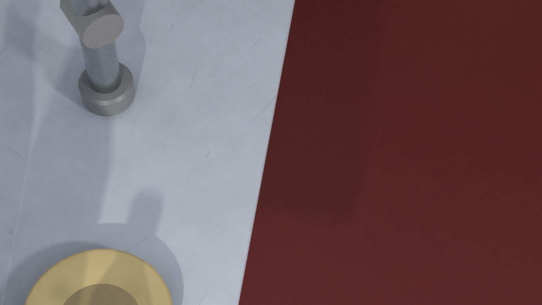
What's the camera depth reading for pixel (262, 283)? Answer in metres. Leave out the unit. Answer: 2.047
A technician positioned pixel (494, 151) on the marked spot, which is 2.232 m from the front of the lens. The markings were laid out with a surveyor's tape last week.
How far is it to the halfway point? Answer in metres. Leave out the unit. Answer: 1.116
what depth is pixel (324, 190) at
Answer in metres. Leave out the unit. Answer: 2.166
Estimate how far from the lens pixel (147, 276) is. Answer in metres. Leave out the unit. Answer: 1.152
